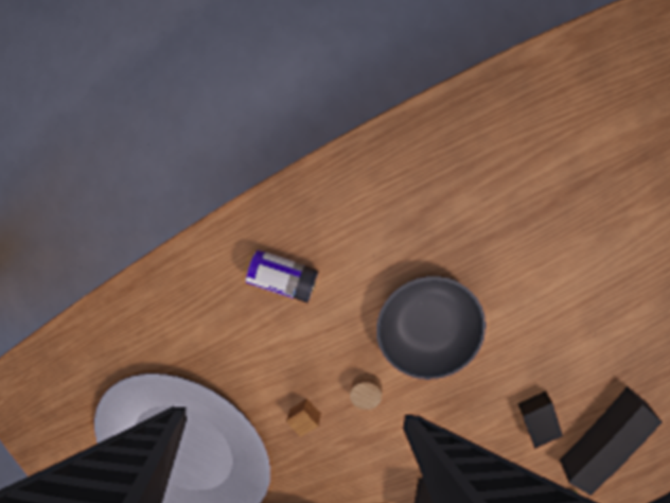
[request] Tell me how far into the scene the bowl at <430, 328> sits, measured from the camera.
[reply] roughly 449 mm
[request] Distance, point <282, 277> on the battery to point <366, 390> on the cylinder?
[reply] roughly 143 mm
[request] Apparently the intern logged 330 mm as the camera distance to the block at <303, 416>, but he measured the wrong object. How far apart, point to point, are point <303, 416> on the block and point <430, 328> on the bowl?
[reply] roughly 158 mm
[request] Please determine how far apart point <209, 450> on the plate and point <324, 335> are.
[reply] roughly 213 mm
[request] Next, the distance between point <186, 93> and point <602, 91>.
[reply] roughly 1004 mm
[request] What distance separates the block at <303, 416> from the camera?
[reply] roughly 464 mm
